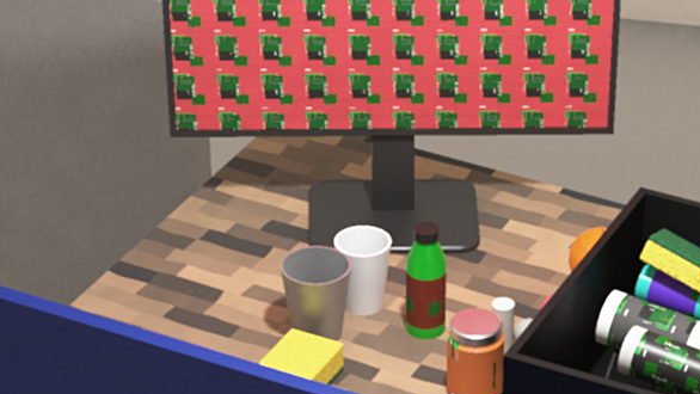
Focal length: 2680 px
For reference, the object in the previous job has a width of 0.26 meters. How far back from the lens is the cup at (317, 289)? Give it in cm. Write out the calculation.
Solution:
Actual size ≈ 7.6 cm
Edge pixels: (284, 287), (347, 296)
Size in pixels = √((347 - 284)² + (296 - 287)²) = 64 px
Depth = focal length × actual size / size in pixels = 2680 × 7.6 / 64 = 318.2 cm
